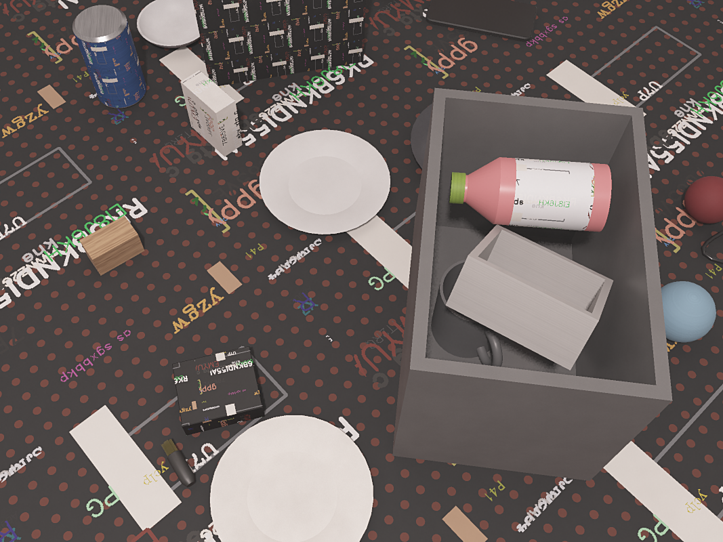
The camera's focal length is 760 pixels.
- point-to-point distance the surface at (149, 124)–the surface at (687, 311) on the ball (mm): 693
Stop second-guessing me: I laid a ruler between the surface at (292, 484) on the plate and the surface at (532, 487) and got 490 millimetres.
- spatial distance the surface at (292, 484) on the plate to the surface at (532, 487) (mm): 490
